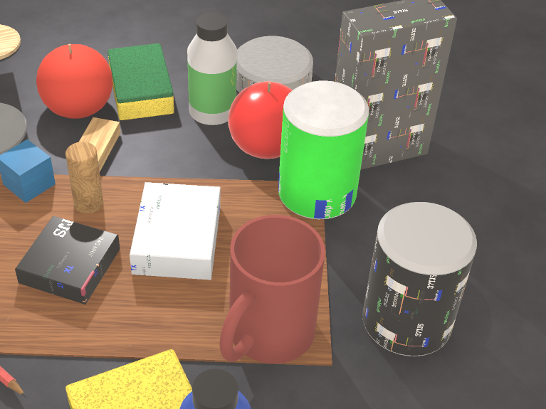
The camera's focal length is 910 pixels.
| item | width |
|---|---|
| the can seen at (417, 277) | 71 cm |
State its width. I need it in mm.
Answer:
About 71 millimetres, going by the photo. Is 71 cm a typo?
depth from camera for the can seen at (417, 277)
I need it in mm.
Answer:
662 millimetres
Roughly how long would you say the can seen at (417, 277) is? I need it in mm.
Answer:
125 millimetres
